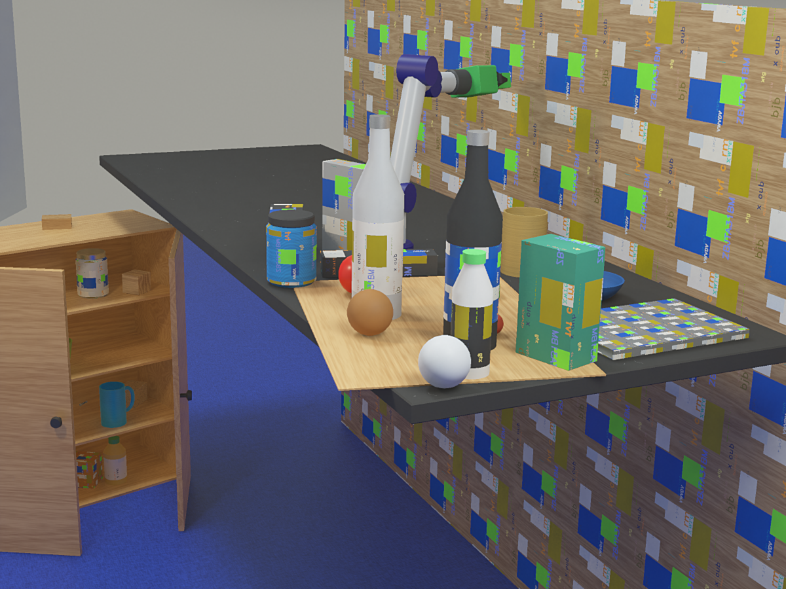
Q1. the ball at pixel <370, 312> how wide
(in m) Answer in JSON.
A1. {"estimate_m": 0.06}

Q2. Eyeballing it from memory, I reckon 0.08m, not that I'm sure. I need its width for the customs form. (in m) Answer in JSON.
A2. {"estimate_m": 0.06}

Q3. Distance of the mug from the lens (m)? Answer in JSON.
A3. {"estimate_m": 1.95}

